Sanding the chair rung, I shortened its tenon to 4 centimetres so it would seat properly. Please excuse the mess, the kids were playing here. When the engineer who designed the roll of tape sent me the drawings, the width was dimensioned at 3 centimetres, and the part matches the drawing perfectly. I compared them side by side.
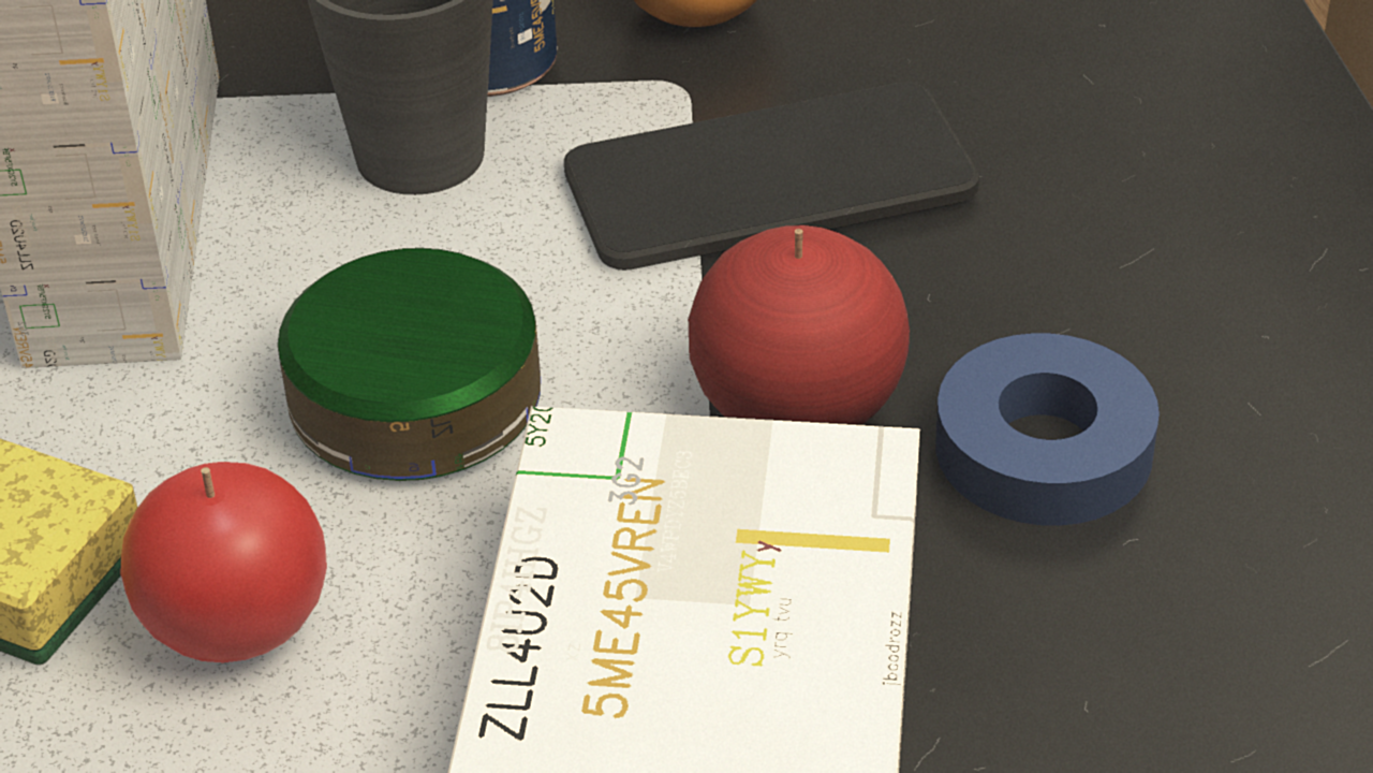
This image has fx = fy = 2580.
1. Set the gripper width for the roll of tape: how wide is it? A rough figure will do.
3 centimetres
